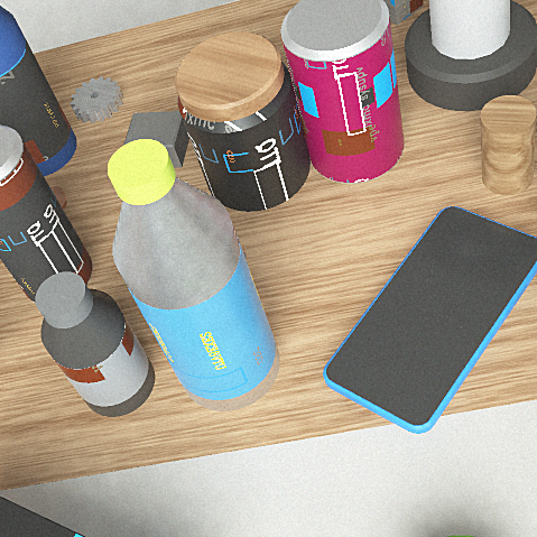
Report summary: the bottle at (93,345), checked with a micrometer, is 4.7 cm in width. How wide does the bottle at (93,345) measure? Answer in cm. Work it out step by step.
True size = 4.7 cm, as given
So the width is 4.7 cm.
